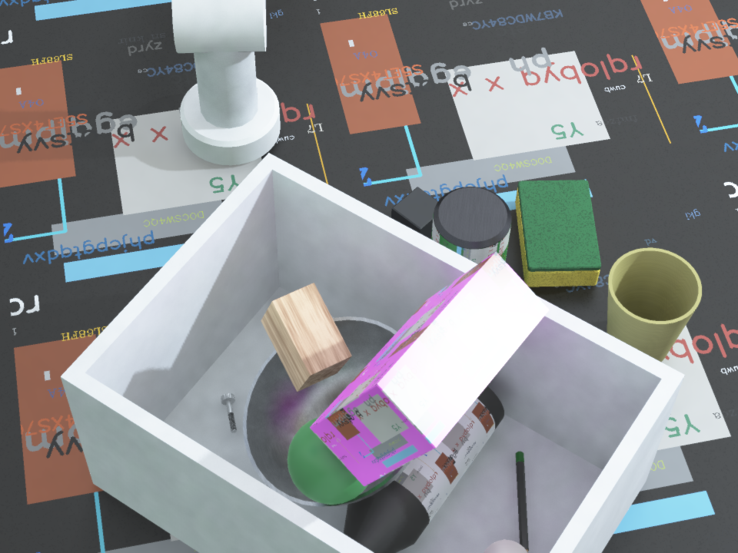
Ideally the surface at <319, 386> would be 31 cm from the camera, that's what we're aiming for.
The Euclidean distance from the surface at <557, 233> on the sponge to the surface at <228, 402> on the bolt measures 34 cm.
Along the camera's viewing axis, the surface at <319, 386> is 119 cm out.
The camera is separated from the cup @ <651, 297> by 128 cm.
